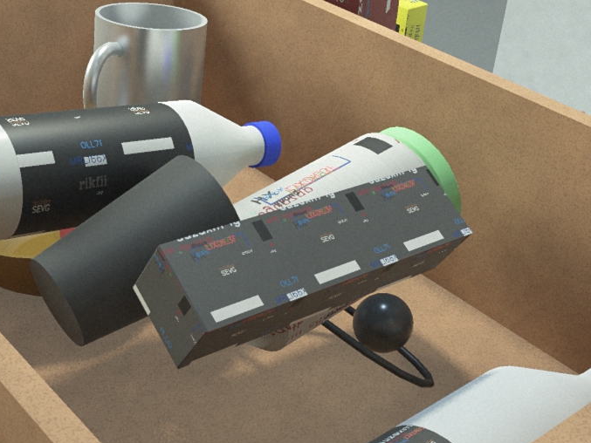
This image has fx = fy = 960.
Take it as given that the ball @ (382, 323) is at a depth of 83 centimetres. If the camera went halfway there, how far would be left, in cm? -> 41.5 centimetres.
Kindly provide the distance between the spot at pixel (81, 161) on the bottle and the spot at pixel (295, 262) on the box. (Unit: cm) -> About 18.8 centimetres.
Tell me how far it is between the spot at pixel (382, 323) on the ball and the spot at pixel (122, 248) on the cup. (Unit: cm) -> About 27.7 centimetres.
